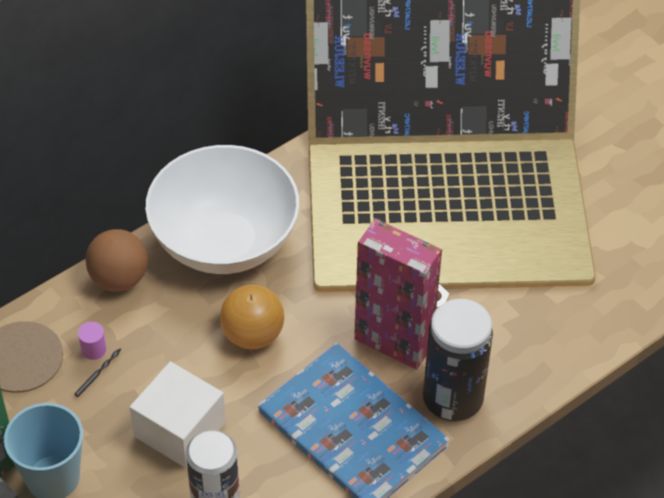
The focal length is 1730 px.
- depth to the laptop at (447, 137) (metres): 2.2
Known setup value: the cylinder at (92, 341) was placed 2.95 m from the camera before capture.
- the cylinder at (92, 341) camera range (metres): 2.95
